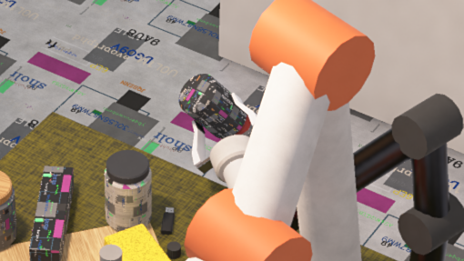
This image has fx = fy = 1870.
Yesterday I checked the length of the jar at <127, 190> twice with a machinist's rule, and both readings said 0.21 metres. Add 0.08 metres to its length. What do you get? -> 0.29 metres.
